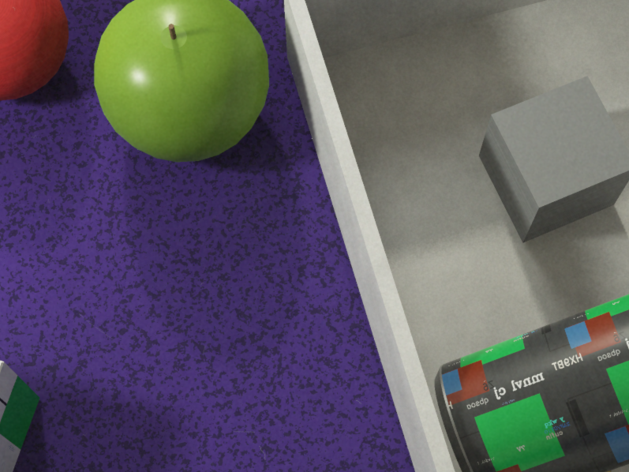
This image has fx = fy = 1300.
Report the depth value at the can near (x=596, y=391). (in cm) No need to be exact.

52 centimetres

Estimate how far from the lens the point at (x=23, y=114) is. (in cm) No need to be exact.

65 centimetres

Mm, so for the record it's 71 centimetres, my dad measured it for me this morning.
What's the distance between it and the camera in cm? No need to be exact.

71 centimetres

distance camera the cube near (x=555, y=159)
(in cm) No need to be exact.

64 centimetres

